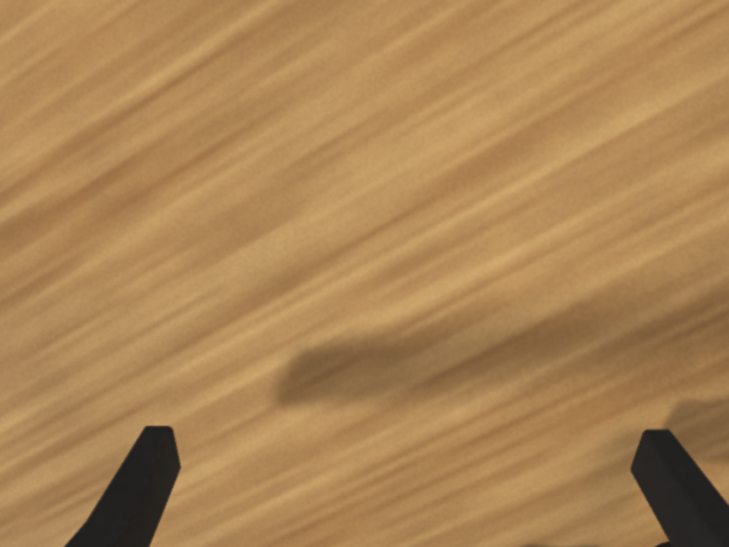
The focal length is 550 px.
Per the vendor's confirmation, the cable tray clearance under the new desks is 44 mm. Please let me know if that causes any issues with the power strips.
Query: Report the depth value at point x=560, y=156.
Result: 120 mm
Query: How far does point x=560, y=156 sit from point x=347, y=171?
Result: 47 mm
